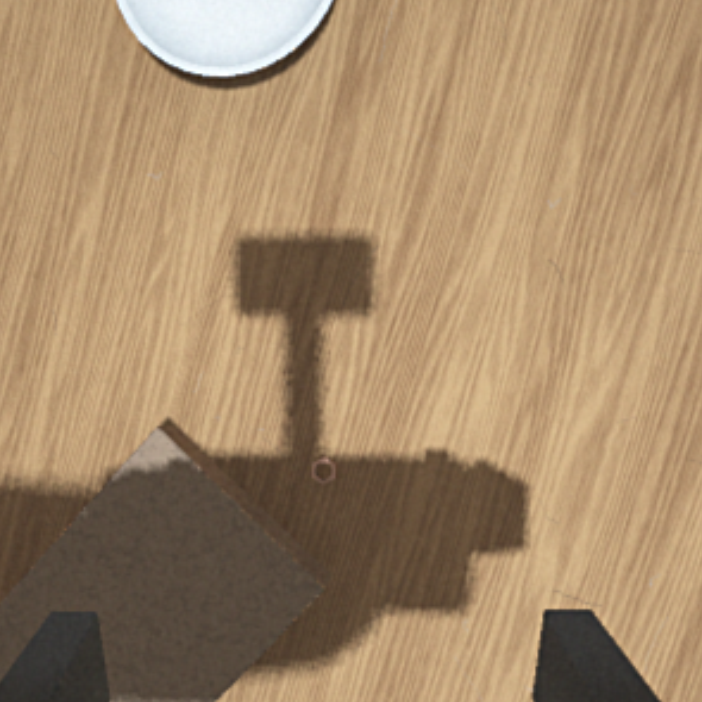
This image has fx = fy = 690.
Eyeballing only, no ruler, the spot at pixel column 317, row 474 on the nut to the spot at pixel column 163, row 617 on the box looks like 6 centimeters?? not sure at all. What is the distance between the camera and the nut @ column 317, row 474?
27 centimeters

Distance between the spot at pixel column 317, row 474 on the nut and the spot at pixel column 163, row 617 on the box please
8 centimeters

